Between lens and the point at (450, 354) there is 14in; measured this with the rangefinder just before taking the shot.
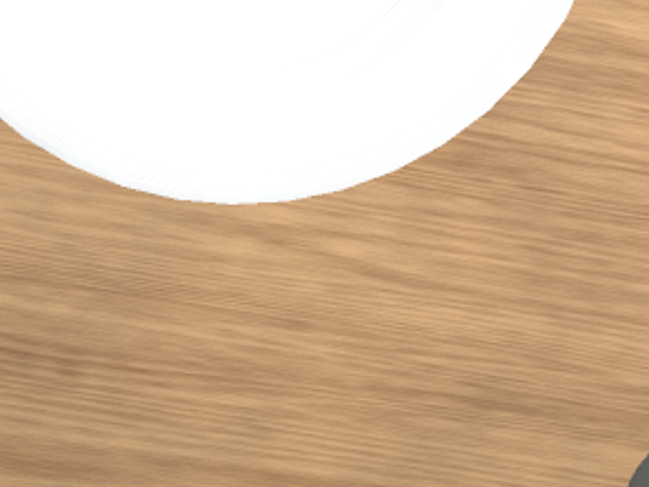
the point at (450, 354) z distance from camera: 14in
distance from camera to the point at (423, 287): 13.4in
